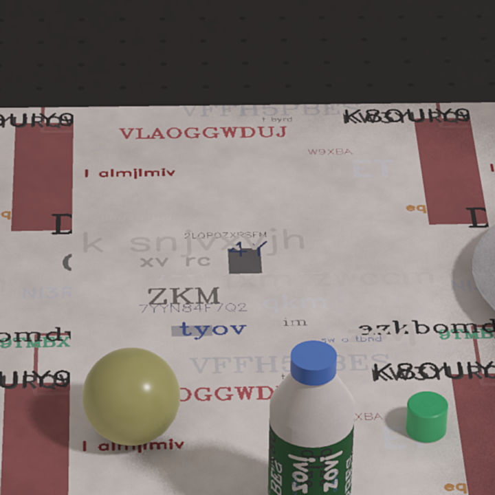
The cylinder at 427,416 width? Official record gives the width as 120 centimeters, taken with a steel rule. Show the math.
120 centimeters can't be right, so I'll go by the picture.
Depth ≈ 198.8 cm
Endpoints: (406, 415), (446, 418)
Span in the image = sqrt((446 - 406)^2 + (418 - 415)^2) = 40 px
Focal length ≈ 2890 px
Actual span = depth * span in the image / focal length = 198.8 * 40 / 2890 = 2.8 cm
